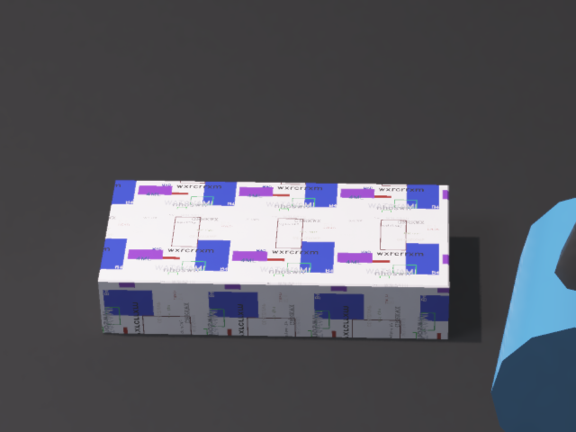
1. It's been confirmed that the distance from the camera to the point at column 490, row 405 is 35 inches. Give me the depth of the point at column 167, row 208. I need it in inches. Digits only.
37.1
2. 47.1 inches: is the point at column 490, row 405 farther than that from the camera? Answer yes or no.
No
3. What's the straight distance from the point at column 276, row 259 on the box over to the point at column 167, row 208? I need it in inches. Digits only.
2.2
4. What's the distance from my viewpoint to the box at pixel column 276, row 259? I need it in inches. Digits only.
36.1
